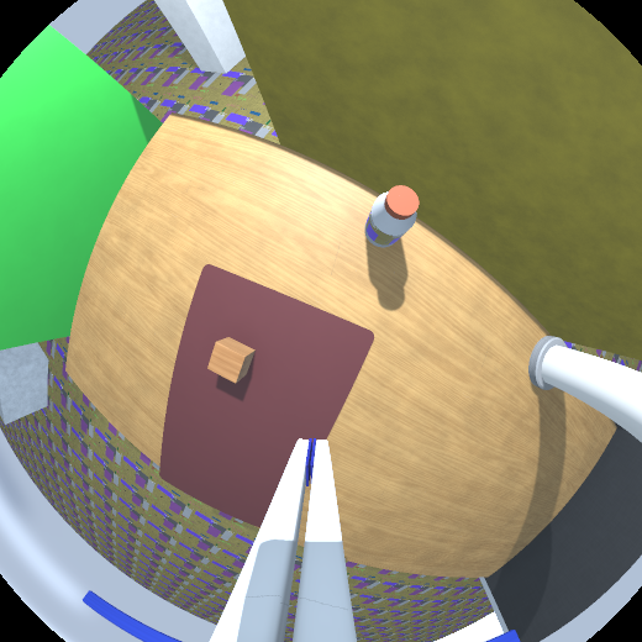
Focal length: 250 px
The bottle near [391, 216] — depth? 21.6 centimeters
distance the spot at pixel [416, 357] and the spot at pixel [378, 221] 18.5 centimeters
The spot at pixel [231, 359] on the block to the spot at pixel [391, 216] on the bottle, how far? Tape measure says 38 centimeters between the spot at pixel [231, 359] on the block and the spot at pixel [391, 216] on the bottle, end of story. 38 centimeters
